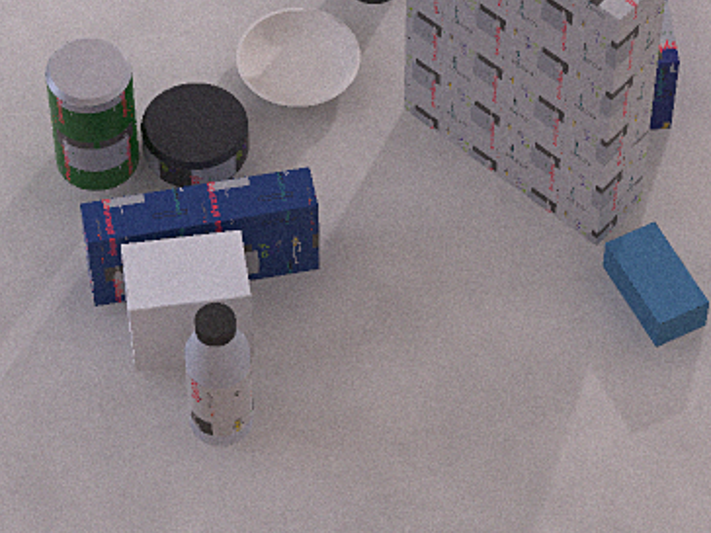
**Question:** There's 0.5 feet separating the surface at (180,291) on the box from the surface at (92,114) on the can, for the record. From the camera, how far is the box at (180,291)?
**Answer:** 7.5 feet

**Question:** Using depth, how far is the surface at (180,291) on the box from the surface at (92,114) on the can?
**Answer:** 0.5 feet

